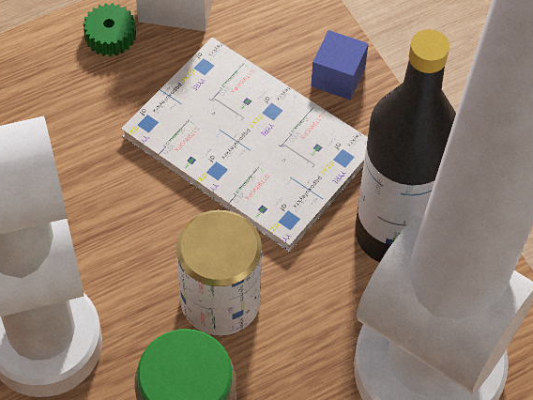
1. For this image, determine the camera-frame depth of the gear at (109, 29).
1.44 meters
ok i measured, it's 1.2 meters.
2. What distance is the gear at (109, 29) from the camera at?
1.2 meters
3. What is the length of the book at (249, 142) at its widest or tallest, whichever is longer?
0.18 meters
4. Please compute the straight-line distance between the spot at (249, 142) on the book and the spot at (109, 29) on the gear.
0.16 meters
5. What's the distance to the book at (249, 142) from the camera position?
1.15 meters
